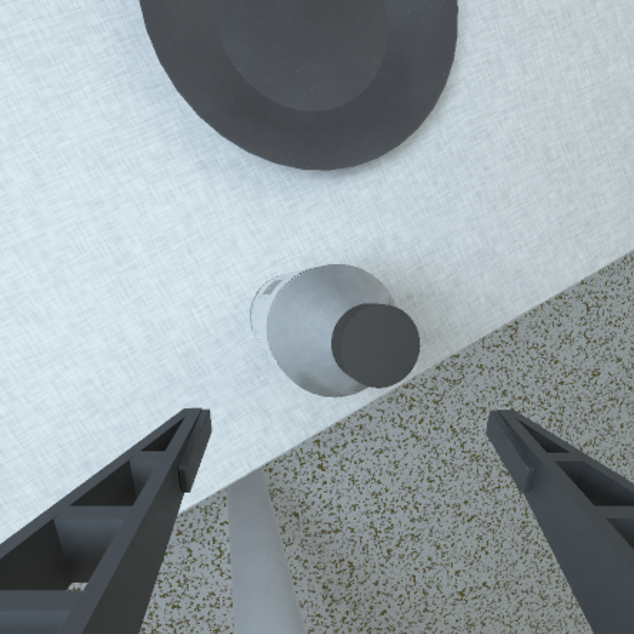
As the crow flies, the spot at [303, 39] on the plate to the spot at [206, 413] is 31.1 cm.
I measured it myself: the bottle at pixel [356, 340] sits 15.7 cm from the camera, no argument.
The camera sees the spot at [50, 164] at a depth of 30.6 cm.
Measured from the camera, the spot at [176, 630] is 116 cm away.
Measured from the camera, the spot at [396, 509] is 127.6 cm away.
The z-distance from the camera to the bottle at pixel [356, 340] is 15.7 cm.
